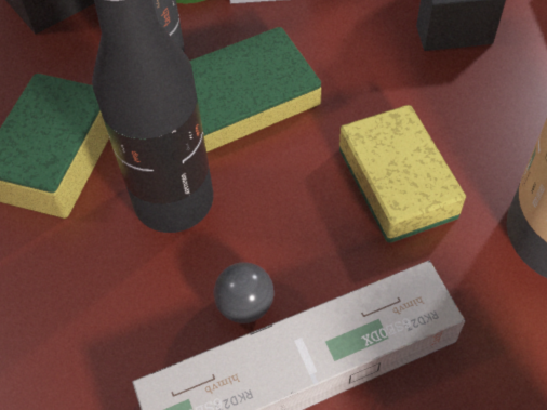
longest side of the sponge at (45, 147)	102 mm.
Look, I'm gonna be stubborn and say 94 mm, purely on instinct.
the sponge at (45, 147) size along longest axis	102 mm.
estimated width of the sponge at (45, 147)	71 mm.
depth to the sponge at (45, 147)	557 mm.
